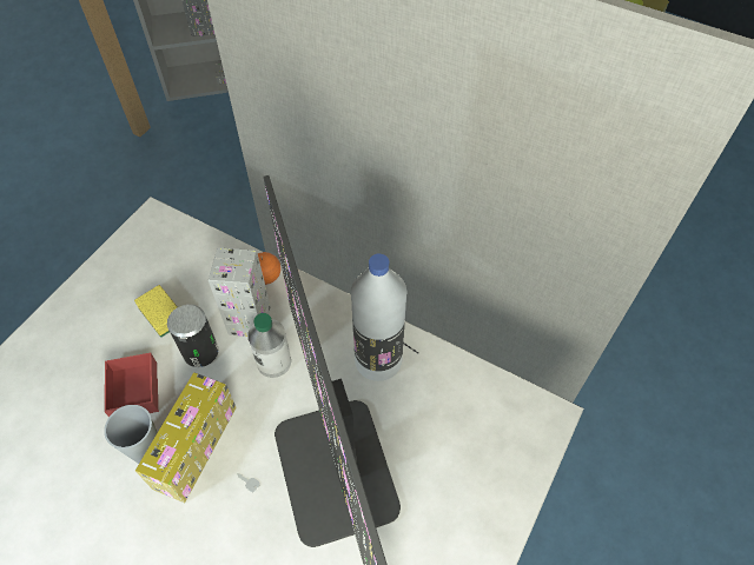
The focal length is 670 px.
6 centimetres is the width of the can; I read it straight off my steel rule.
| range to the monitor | 108 centimetres |
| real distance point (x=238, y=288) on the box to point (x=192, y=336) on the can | 11 centimetres |
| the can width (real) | 6 centimetres |
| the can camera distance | 108 centimetres |
